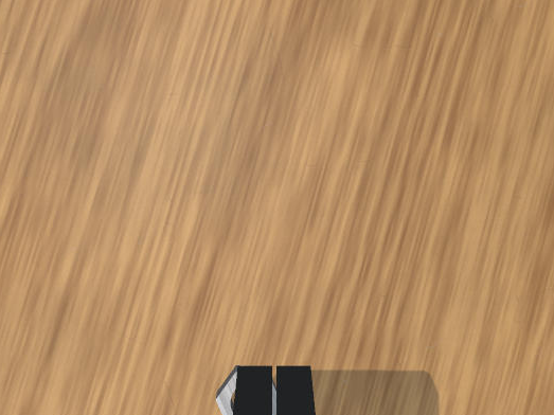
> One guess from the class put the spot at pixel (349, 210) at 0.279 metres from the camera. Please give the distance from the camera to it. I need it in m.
0.262
